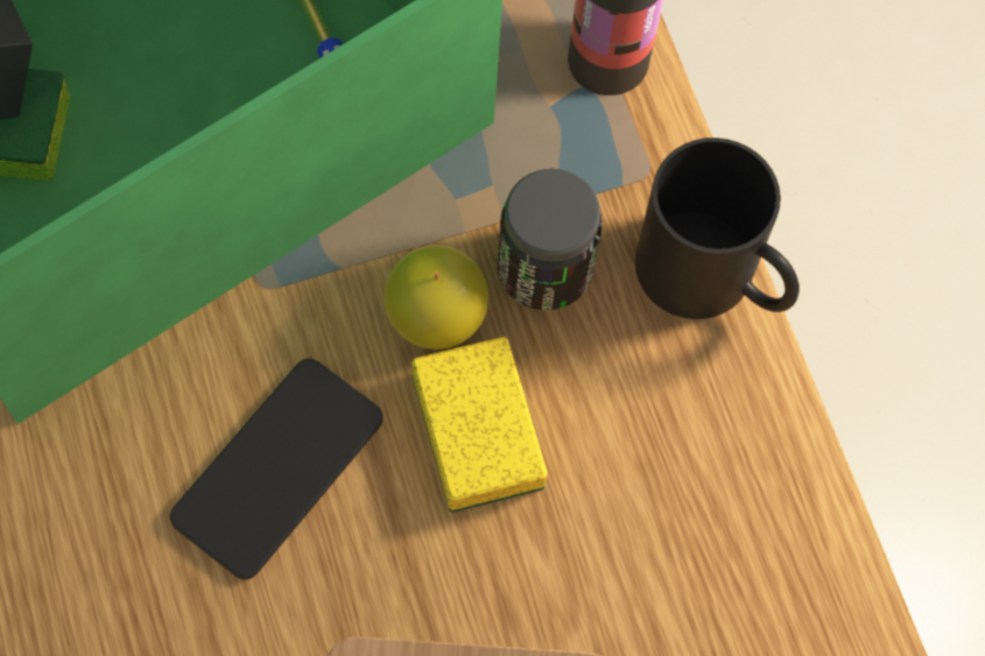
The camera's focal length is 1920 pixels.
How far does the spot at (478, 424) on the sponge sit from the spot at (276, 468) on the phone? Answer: Around 0.5 feet, point to point.
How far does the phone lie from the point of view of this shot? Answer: Roughly 4.2 feet from the viewpoint.
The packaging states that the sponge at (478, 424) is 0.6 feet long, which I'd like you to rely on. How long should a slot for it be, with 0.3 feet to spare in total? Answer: Going by the figure you gave, it's 0.9 feet.
